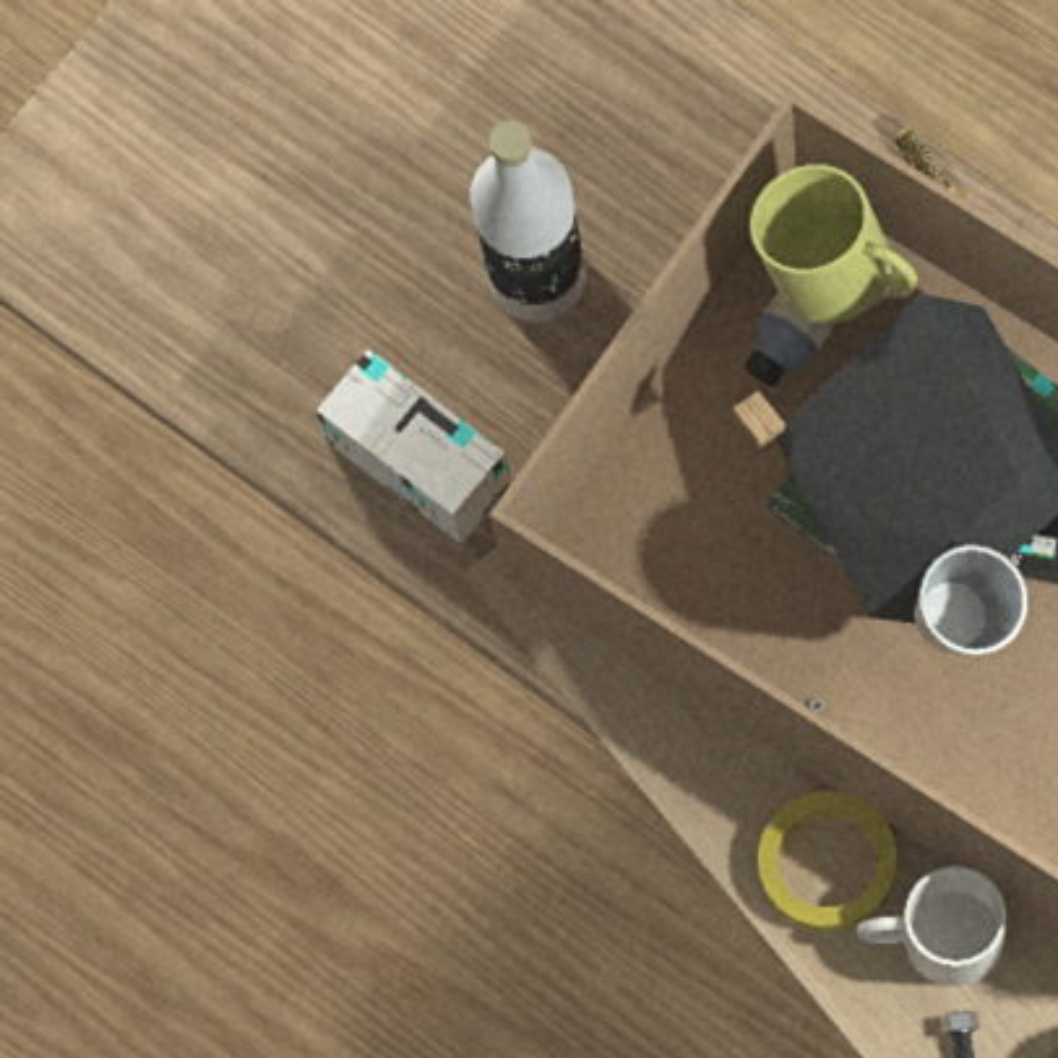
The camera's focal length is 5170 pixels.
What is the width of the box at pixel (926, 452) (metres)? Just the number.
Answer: 0.19
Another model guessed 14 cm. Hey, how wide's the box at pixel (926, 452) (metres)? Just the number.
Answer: 0.19
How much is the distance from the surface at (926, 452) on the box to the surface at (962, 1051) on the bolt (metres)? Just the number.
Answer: 0.45
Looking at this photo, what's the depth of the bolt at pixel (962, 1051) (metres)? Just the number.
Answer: 3.87
